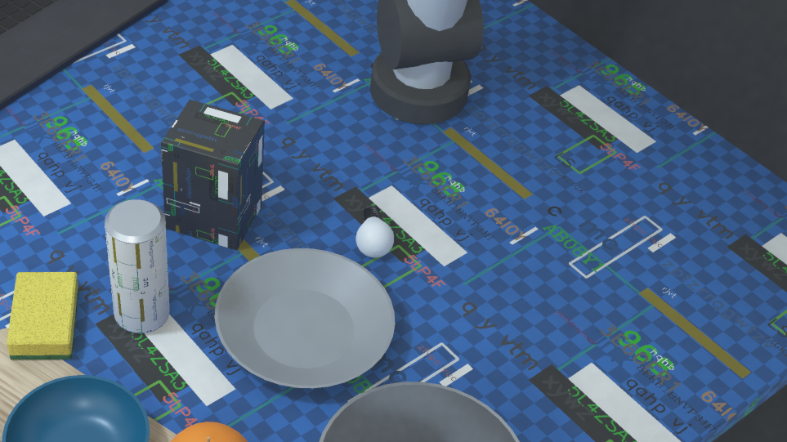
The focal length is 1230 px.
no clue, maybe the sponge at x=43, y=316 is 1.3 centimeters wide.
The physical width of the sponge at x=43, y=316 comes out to 6 centimeters.
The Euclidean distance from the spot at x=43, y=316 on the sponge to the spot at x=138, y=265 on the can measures 11.8 centimeters.
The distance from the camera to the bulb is 121.4 centimeters.
